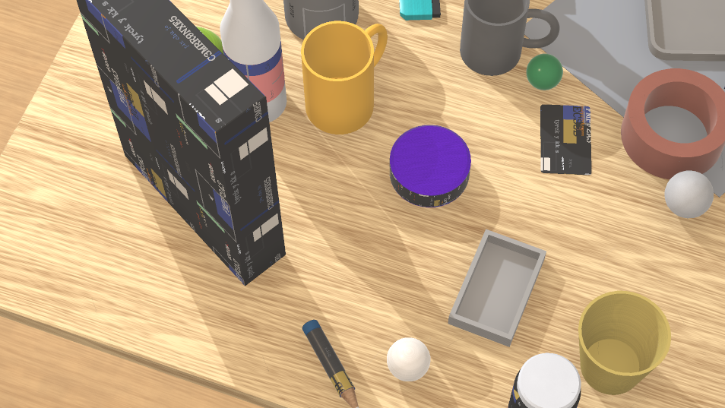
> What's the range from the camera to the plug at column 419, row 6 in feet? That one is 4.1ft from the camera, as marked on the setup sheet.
4.1ft
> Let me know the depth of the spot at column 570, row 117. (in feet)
about 3.9ft
